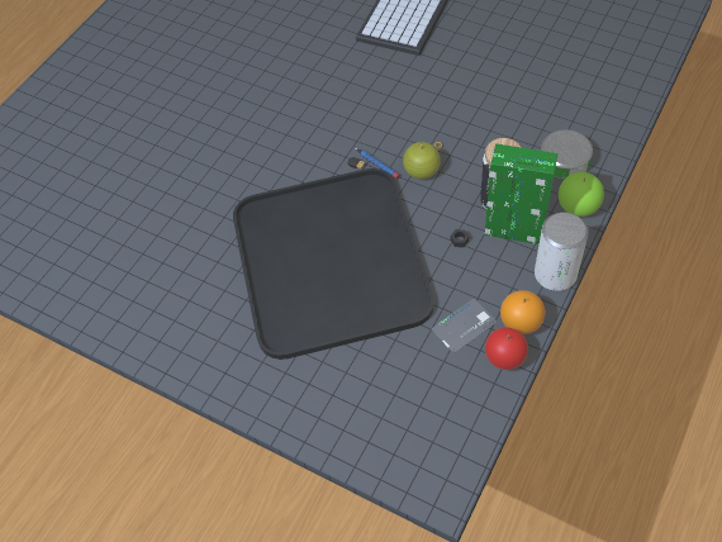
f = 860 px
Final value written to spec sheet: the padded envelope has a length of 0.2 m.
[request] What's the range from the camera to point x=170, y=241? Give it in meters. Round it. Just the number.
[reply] 1.4
